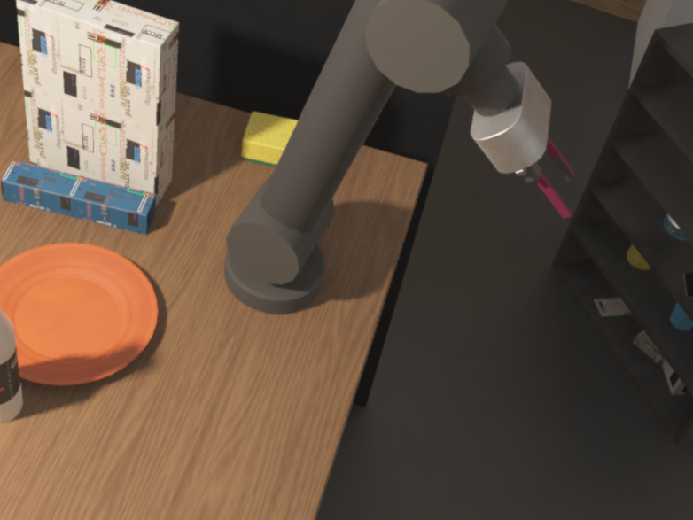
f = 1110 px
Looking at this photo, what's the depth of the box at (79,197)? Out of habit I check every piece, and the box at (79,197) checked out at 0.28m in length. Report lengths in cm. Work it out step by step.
Physical span = 28.0 cm (as stated)
Opposite edges: (1, 178), (153, 215)
Apparent span = sqrt((153 - 1)^2 + (215 - 178)^2) = 156 px
Depth = focal length * physical span / apparent span = 1110 * 28.0 / 156 = 199.2 cm
